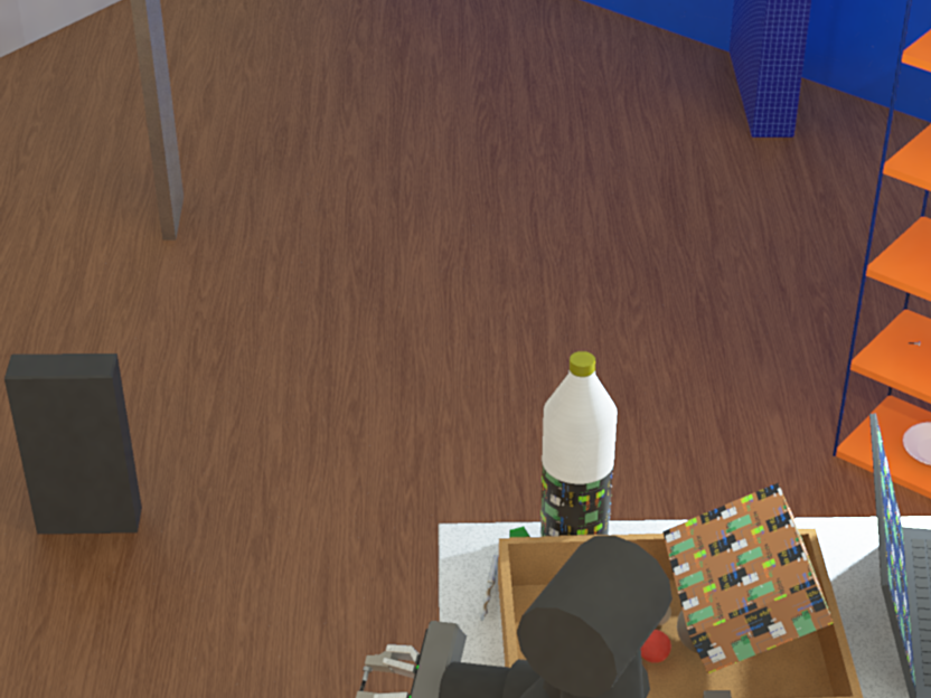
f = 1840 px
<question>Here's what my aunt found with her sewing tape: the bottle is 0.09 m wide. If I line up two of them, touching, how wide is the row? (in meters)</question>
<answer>0.18</answer>
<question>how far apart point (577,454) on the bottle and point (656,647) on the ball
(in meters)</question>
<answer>0.26</answer>
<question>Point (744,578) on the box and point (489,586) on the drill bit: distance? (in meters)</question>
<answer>0.38</answer>
